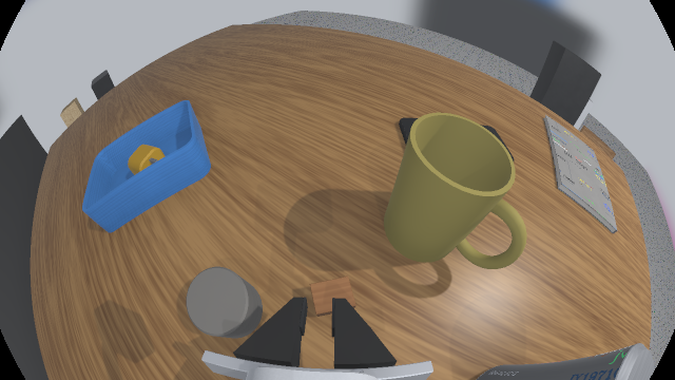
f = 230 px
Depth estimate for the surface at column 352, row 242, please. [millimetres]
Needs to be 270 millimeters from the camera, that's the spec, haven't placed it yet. Approximately 179 millimeters.
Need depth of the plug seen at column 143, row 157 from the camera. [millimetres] Approximately 192 millimeters.
